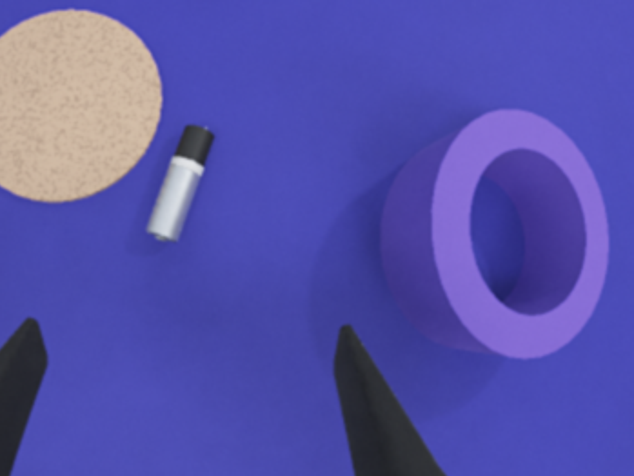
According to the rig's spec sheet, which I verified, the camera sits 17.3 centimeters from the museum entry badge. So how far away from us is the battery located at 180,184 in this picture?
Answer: The battery located at 180,184 sits 19.4 centimeters from the camera.
